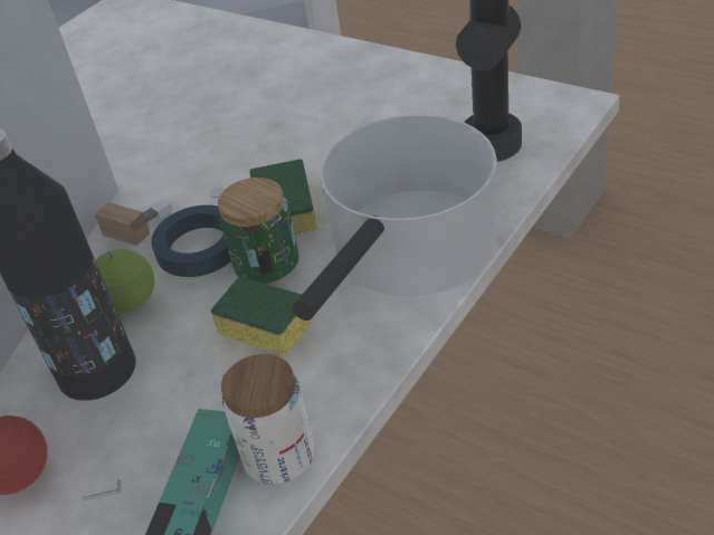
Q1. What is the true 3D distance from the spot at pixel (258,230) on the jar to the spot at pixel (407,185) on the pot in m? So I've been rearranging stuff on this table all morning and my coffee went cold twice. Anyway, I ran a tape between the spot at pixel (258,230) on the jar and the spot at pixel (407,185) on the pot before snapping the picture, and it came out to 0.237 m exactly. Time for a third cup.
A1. 0.237 meters

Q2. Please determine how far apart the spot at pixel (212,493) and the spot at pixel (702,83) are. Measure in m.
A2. 2.563 meters

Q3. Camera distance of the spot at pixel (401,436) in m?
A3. 2.071 meters

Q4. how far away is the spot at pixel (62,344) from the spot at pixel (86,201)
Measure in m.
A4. 0.314 meters

